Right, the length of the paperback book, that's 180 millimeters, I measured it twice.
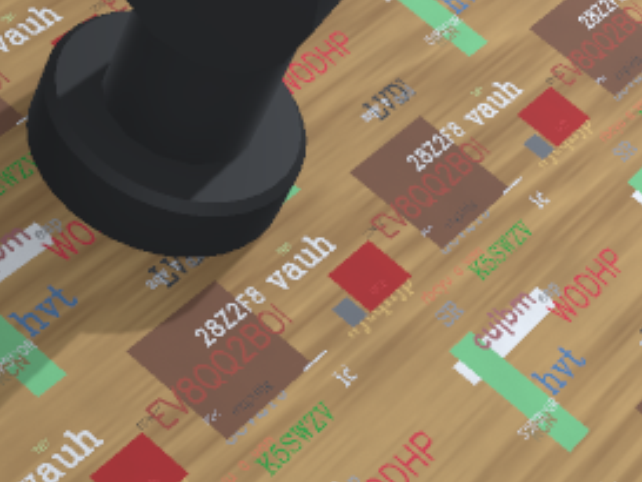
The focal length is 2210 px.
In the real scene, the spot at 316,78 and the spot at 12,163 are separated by 167 millimeters, point to point.
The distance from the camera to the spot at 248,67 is 825 millimeters.
